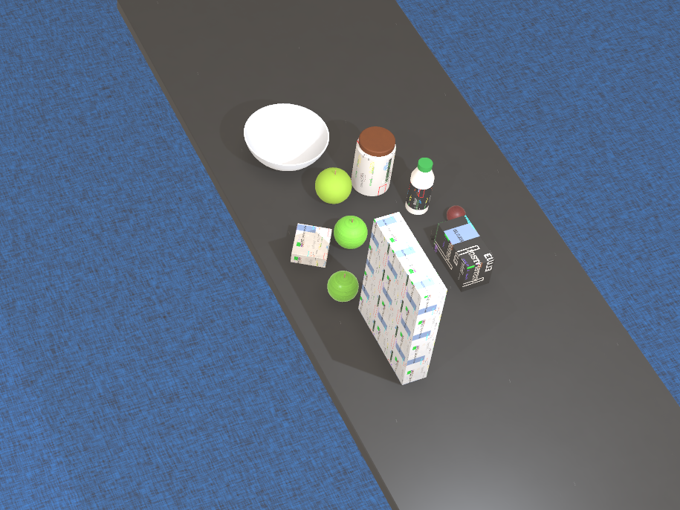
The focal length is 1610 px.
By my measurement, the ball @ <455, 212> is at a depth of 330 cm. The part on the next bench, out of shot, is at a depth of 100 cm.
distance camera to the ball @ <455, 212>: 330 cm
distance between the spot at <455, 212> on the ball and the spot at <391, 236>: 40 cm
